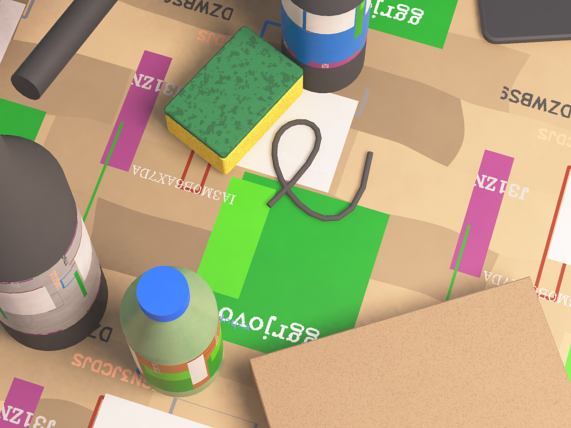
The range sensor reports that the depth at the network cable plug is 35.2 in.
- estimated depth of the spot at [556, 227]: 38.5 in.
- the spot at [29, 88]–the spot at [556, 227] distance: 14.5 in.
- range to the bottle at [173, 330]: 32.7 in.
